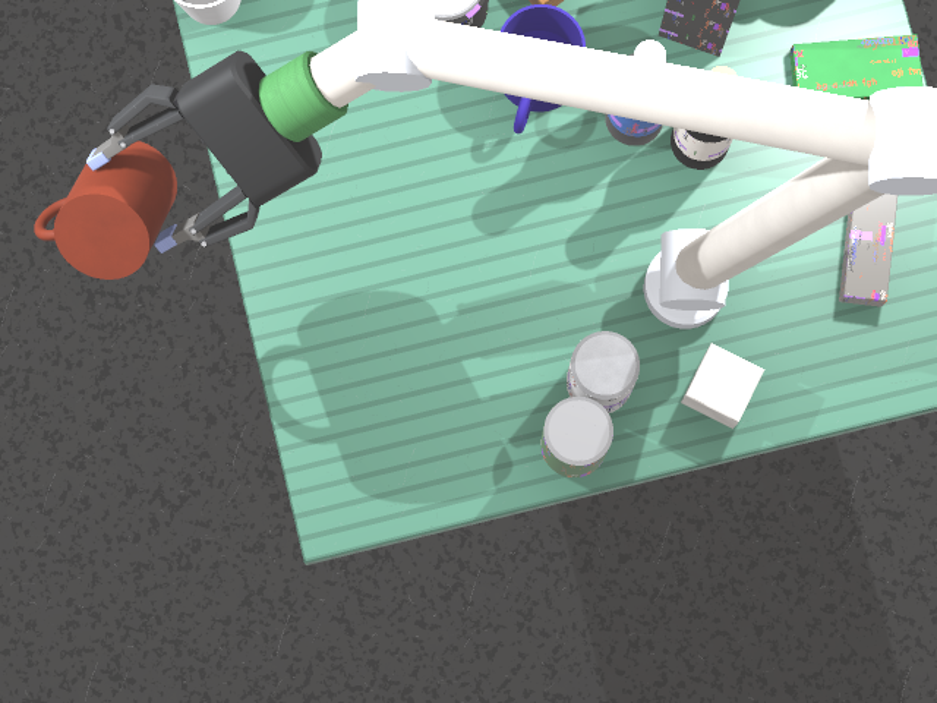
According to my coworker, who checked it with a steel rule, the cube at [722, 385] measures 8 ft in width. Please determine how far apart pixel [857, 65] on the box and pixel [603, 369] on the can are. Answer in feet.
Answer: 1.4 ft.
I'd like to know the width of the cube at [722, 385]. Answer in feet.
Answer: About 0.2 ft, going by the photo. Is 8 ft a typo?
